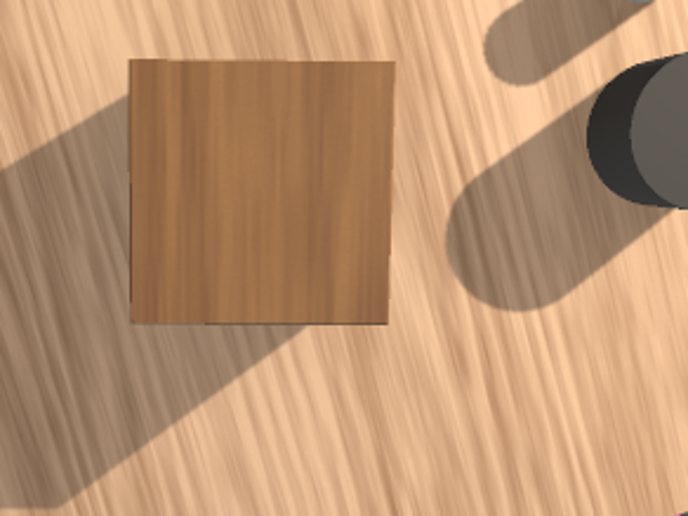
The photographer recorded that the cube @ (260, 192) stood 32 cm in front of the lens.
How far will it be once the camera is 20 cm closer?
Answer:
12 cm.
